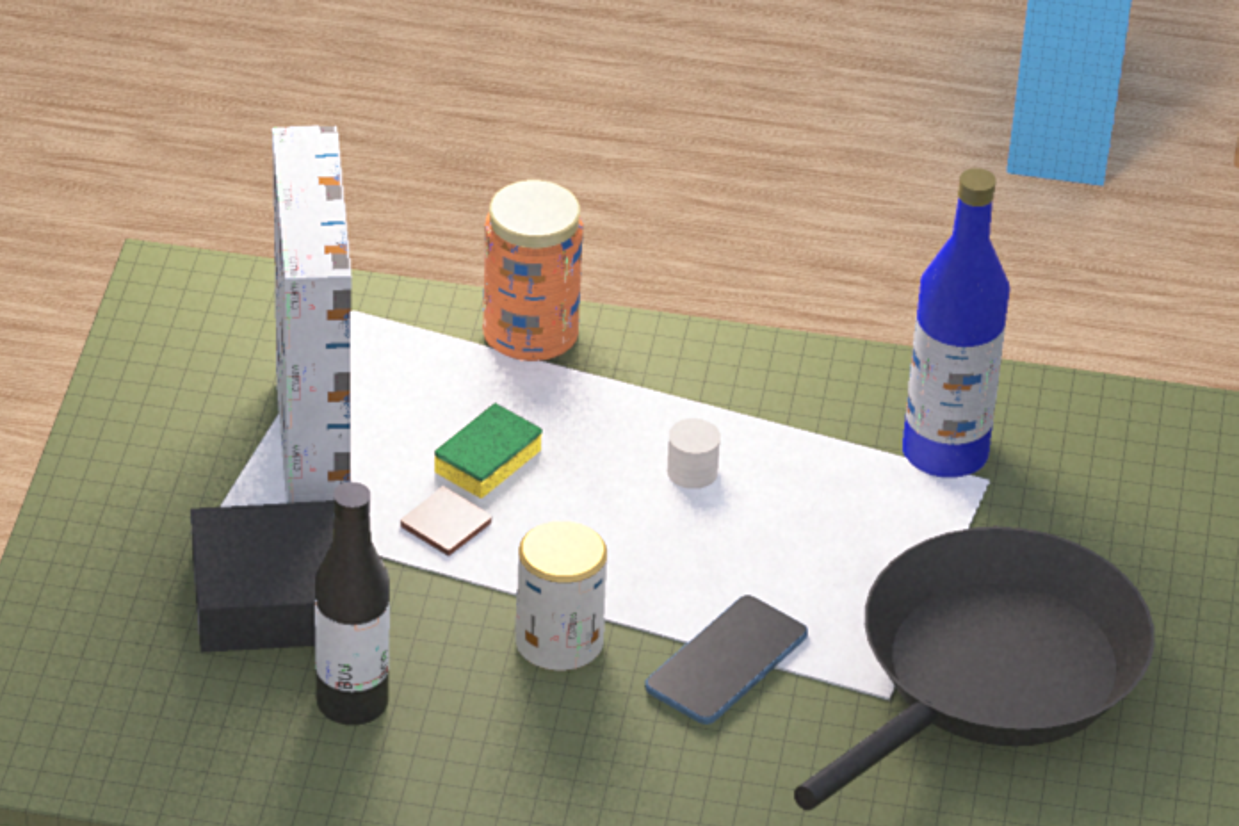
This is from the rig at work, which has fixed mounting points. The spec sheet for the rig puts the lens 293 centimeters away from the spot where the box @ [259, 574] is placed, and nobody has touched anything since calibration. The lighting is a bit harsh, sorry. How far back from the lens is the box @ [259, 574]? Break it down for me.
Depth = 293.0 cm (your figure)
Answer: 293.0 cm
